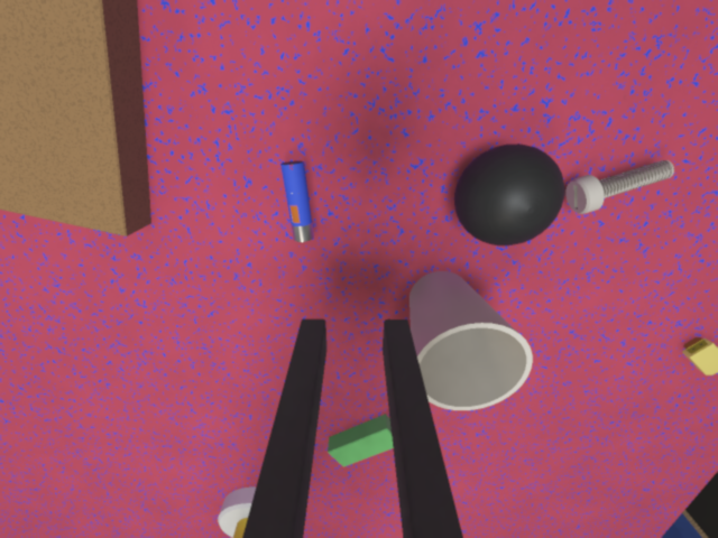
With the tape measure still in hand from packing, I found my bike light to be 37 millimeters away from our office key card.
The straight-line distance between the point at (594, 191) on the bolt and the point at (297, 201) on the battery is 179 millimeters.
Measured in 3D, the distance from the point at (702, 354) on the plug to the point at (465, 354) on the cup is 223 millimeters.
